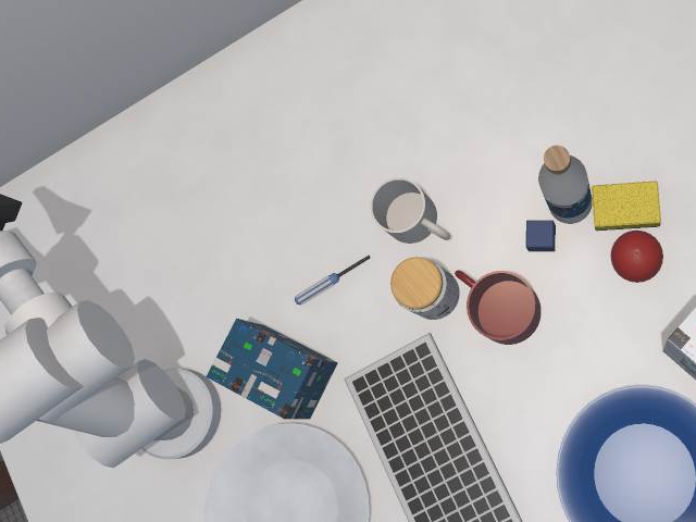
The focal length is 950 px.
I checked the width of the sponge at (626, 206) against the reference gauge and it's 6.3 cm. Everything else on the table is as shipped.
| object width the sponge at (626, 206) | 6.3 cm |
